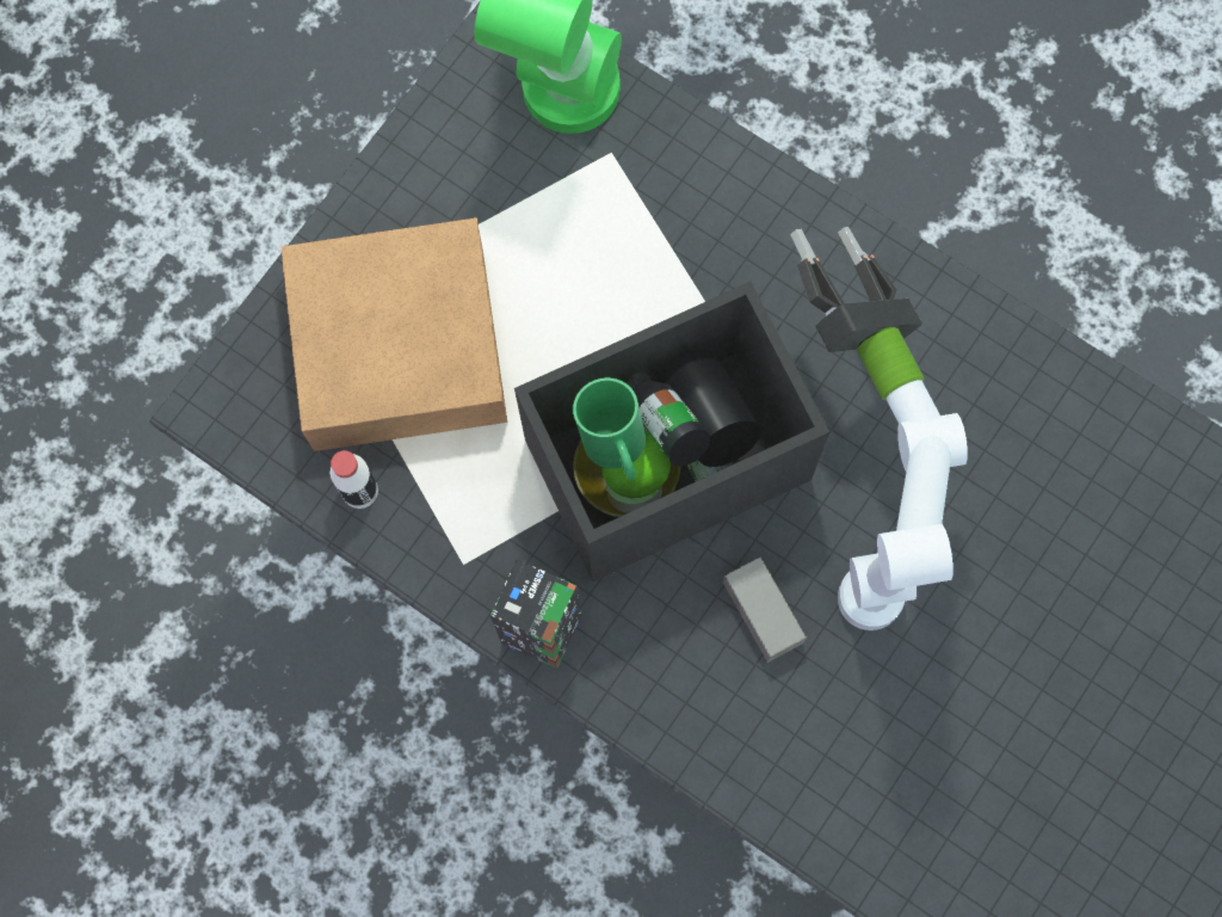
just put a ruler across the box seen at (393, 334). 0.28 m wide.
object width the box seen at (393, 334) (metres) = 0.28
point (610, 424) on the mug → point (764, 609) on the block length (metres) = 0.33
